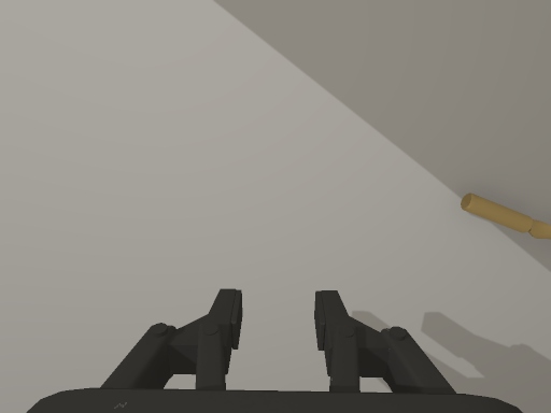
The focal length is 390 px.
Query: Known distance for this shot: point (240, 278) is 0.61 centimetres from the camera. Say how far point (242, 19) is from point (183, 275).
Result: 11.9 centimetres.
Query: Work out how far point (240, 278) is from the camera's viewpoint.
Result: That 0.61 centimetres doesn't fit this picture. I'd estimate 19.2 centimetres.
